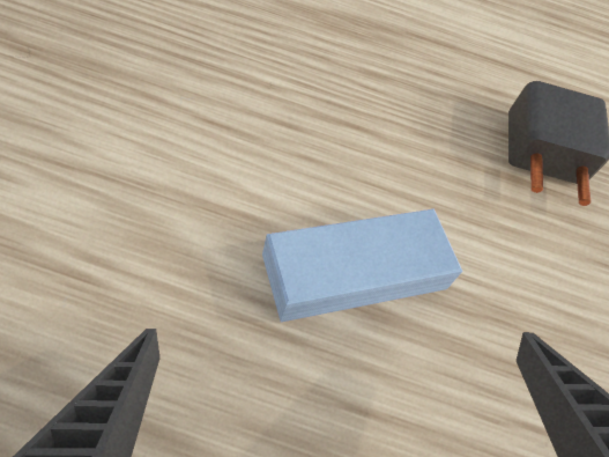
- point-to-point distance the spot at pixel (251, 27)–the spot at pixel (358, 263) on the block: 13 cm.
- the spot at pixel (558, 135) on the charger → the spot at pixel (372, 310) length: 10 cm.
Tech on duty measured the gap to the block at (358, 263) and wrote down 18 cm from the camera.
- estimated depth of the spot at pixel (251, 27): 26 cm.
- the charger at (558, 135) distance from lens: 22 cm.
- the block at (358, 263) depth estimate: 18 cm.
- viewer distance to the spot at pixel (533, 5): 30 cm.
